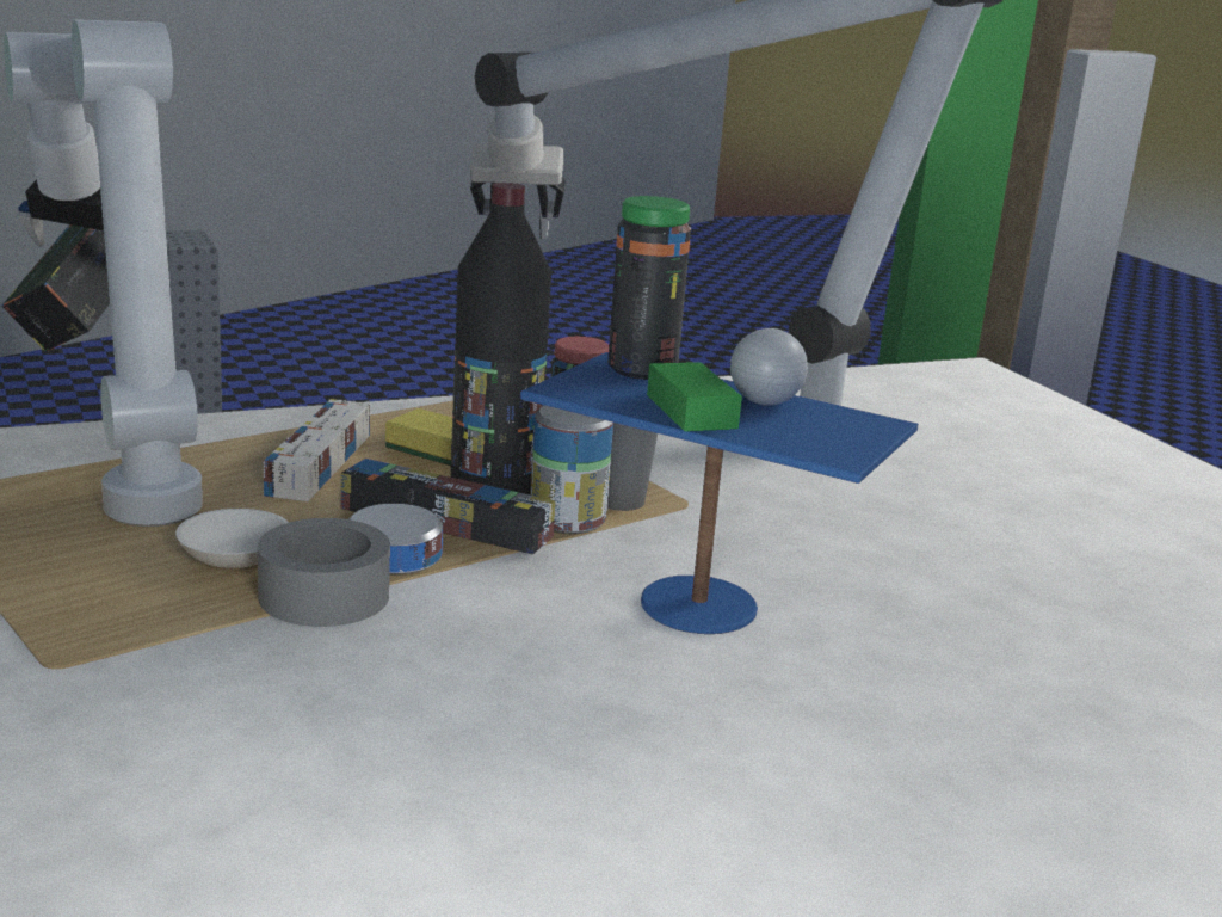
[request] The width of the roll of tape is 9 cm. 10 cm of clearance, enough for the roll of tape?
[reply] yes
